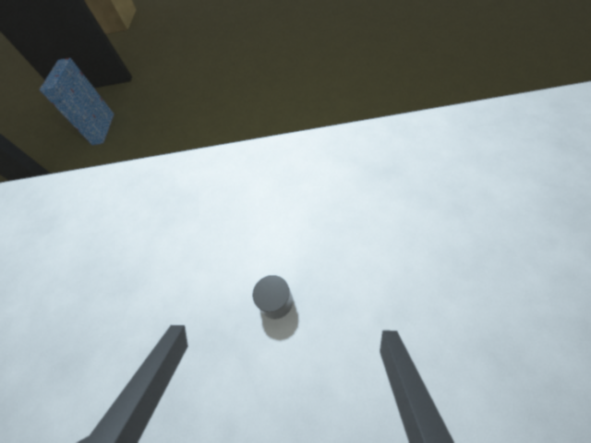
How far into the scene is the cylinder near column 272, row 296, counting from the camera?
roughly 233 millimeters
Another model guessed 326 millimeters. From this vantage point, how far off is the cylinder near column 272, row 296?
roughly 233 millimeters
